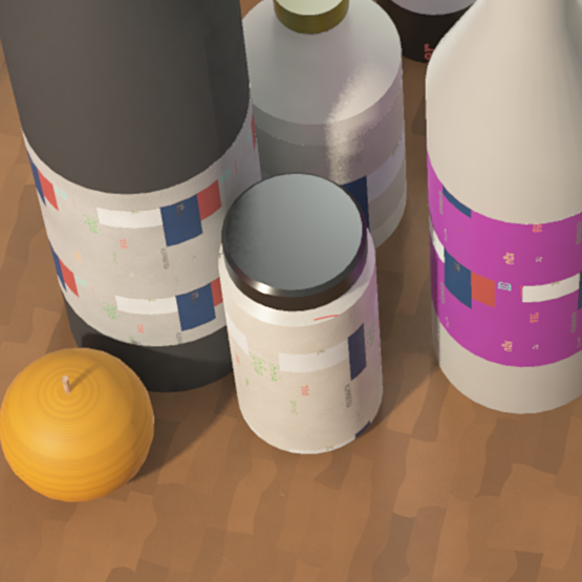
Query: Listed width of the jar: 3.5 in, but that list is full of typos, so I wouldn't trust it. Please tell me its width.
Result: 2.3 in
